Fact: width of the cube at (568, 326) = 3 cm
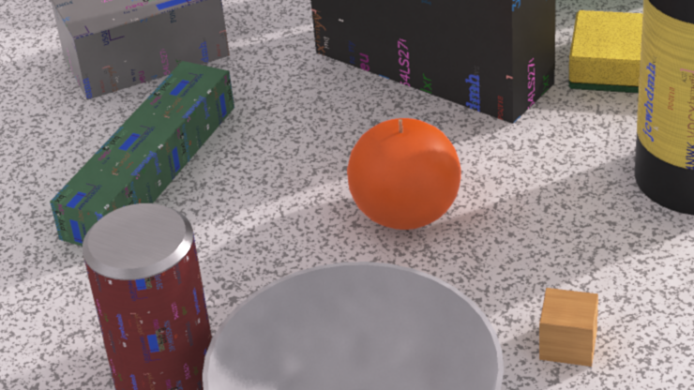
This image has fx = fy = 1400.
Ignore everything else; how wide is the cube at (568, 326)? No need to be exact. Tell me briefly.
3 cm wide.
